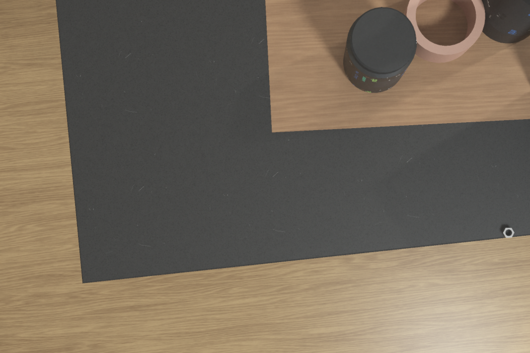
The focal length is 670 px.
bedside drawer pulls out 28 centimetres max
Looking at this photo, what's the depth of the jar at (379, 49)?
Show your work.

True size ≈ 7.8 cm
Edge pixels: (346, 43), (413, 56)
Size in pixels = sqrt((413 - 346)^2 + (56 - 43)^2) = 68 px
Depth = focal length * true size / size in pixels = 670 * 7.8 / 68 = 76.9 cm
